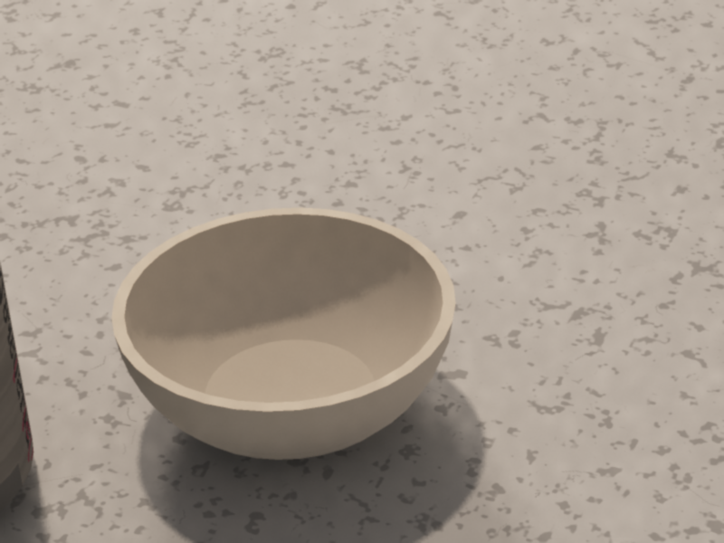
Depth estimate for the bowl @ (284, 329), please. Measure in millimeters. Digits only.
464
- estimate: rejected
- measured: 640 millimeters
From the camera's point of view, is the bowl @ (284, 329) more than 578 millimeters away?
yes
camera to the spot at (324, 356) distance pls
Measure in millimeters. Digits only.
630
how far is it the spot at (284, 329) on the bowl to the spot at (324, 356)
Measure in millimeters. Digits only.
20
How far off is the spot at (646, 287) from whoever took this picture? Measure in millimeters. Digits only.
667
